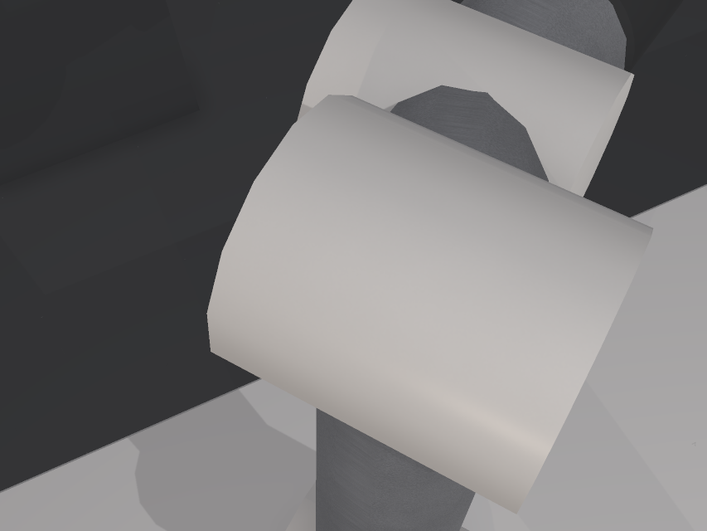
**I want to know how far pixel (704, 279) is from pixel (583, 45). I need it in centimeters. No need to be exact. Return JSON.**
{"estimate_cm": 48}

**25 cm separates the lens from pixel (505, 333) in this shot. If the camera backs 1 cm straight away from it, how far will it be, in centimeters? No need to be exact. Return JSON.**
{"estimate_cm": 26}

